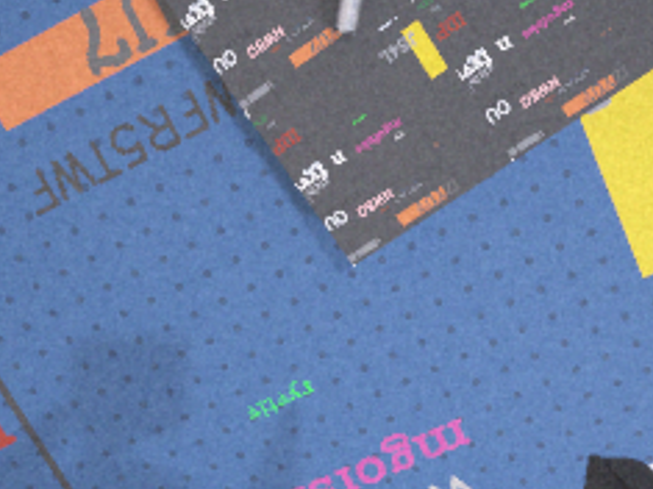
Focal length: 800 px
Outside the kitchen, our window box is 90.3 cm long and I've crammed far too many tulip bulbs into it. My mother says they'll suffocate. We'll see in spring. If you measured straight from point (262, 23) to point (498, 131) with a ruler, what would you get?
8.6 cm

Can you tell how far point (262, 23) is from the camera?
26.1 cm

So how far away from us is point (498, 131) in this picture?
27.1 cm

